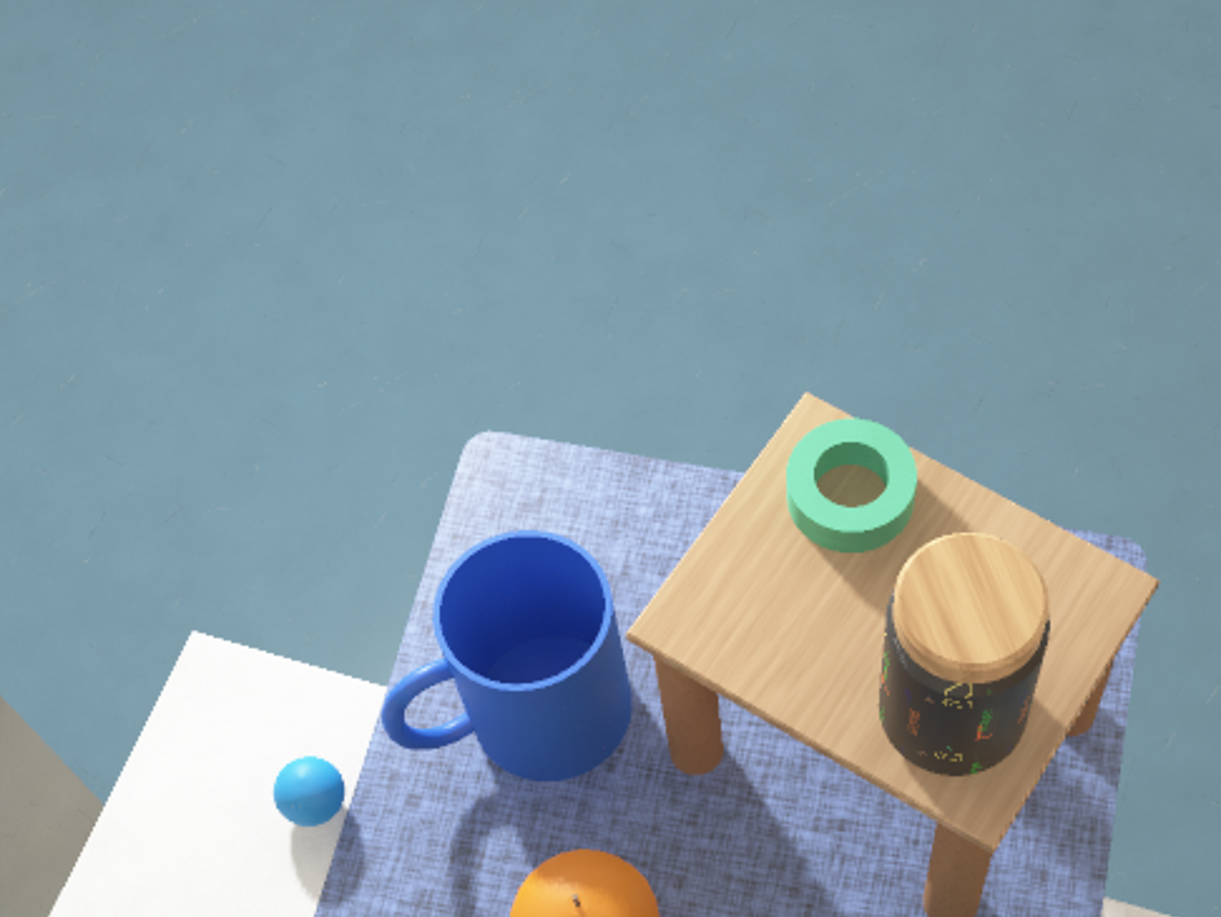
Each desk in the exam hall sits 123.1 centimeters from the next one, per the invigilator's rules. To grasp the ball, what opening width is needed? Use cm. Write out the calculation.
Distance ≈ 87.5 cm
Edges: (275, 791), (342, 791)
Span in pixels = 342 - 275 = 67 px
Focal length ≈ 1910 px
Physical span = distance × span in pixels / focal length = 87.5 × 67 / 1910 = 3.1 cm
